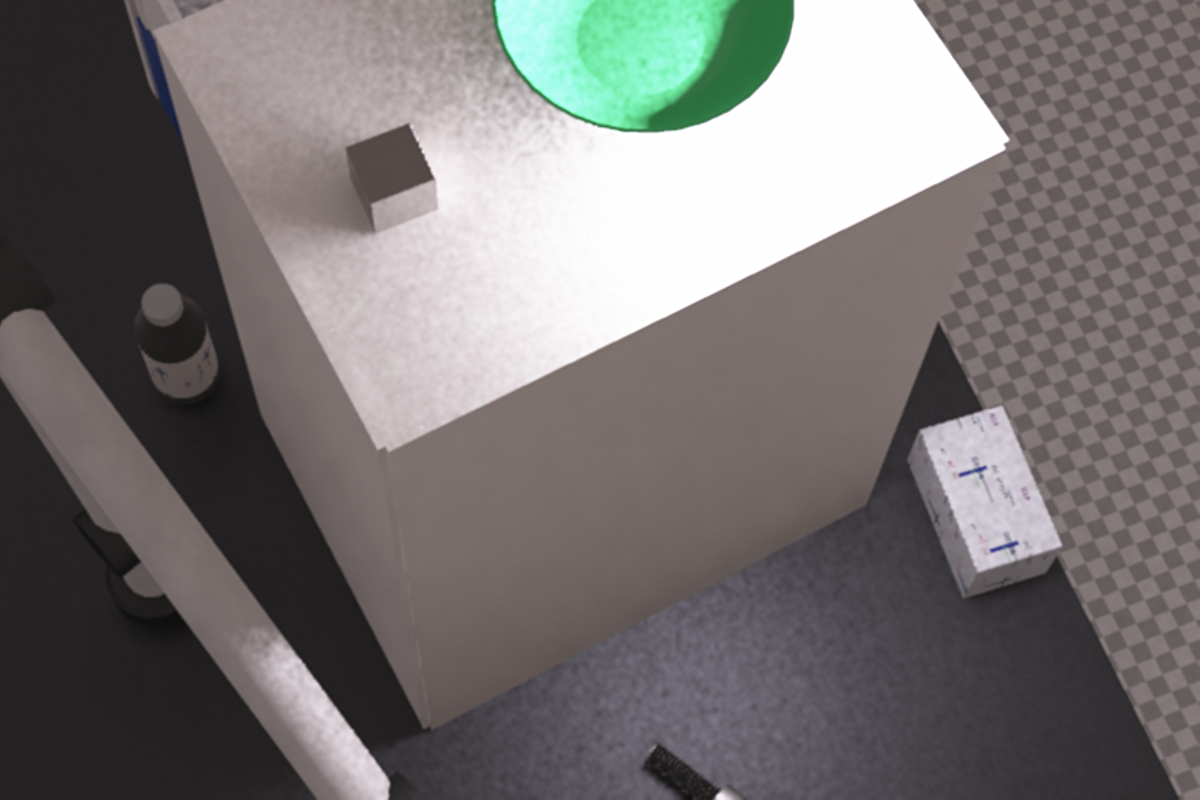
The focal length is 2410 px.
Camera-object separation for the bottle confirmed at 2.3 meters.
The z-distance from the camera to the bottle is 2.3 meters.
